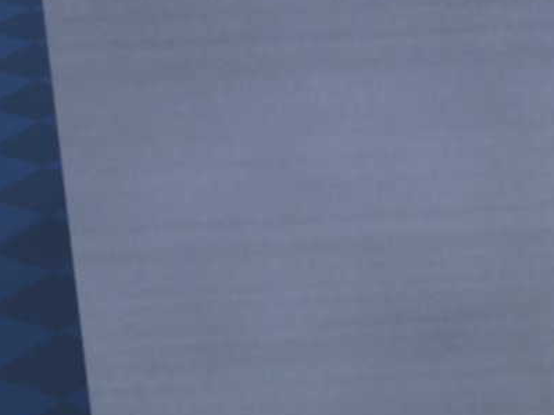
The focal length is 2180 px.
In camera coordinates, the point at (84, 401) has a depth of 468 mm.
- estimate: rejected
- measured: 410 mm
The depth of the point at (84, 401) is 410 mm.
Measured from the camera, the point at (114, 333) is 277 mm away.
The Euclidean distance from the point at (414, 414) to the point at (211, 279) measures 32 mm.
